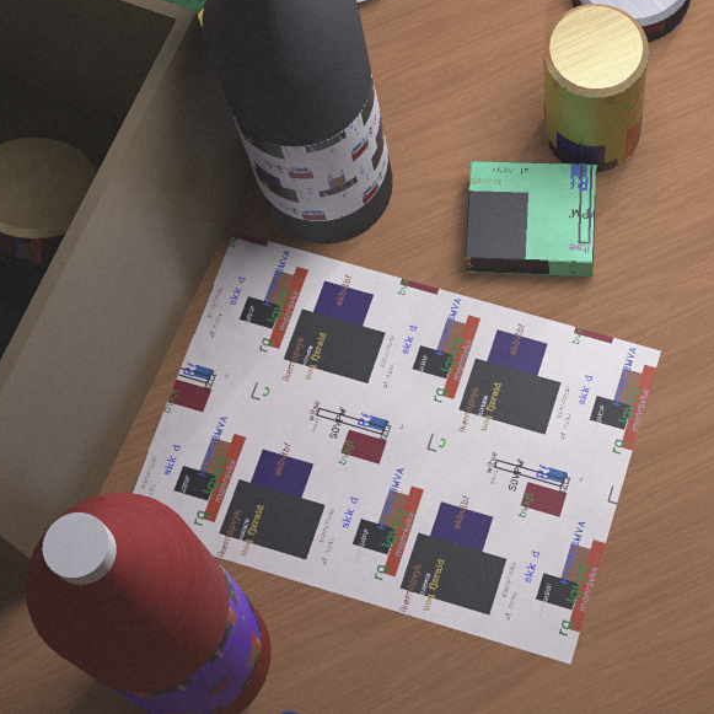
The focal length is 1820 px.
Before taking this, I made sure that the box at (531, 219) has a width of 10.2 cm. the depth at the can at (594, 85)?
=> approx. 137.8 cm
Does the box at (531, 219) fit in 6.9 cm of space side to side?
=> no
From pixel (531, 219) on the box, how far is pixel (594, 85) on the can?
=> approx. 14.1 cm
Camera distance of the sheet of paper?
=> approx. 142.8 cm
